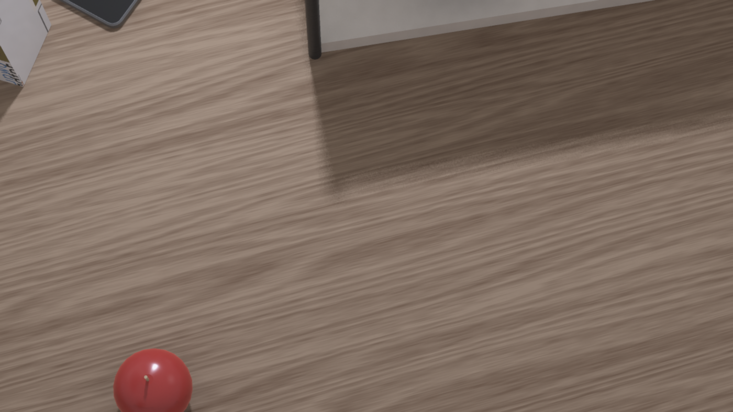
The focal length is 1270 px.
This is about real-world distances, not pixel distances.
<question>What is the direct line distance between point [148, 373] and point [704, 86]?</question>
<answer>56.5 cm</answer>
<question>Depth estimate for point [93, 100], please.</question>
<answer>116.1 cm</answer>
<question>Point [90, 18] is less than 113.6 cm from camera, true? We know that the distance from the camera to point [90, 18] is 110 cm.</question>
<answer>yes</answer>
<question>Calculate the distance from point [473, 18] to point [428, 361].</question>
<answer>29.9 cm</answer>
